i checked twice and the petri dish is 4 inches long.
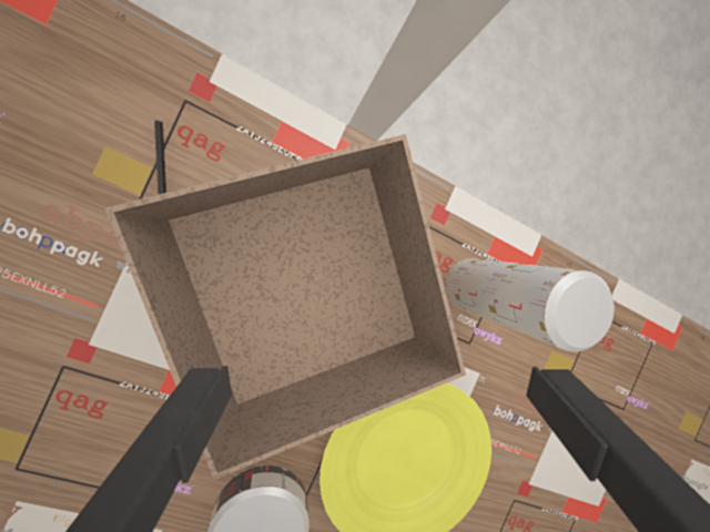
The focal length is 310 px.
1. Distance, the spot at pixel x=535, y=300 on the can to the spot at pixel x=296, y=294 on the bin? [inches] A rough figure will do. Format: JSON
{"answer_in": 8}
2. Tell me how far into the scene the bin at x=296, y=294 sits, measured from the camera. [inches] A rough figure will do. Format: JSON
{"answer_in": 11}
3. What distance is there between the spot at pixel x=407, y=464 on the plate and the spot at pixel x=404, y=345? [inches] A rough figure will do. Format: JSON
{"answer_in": 5}
